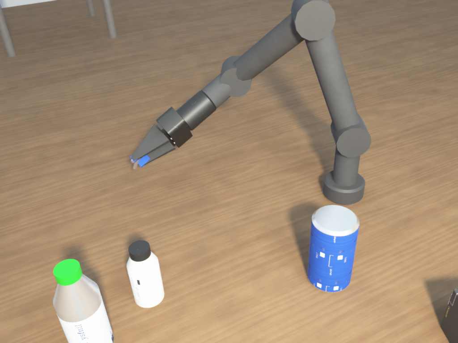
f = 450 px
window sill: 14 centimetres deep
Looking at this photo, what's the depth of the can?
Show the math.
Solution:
Physical size: about 6.3 cm
Edges: (309, 245), (354, 252)
Size in the image = sqrt((354 - 309)^2 + (252 - 245)^2) = 46 px
Distance = focal length * physical size / size in the image = 450 * 6.3 / 46 = 61.6 cm
